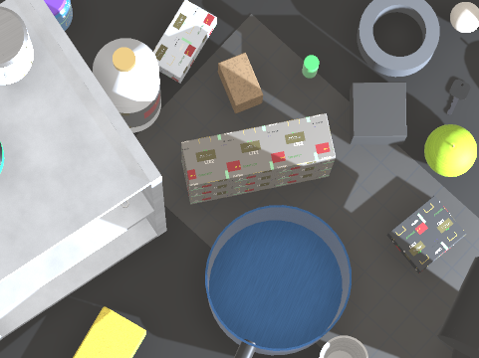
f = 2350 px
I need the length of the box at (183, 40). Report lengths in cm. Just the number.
11
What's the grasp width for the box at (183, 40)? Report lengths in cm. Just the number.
6
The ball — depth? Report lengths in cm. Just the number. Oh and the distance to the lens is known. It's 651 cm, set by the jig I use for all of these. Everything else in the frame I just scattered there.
651
